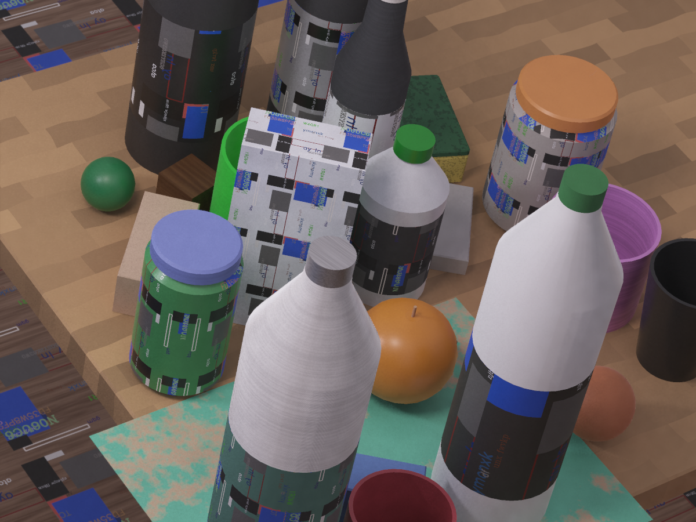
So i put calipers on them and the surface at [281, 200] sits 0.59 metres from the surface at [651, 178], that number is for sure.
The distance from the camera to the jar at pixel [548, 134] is 2.8 metres.
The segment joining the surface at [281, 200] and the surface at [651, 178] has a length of 0.59 metres.
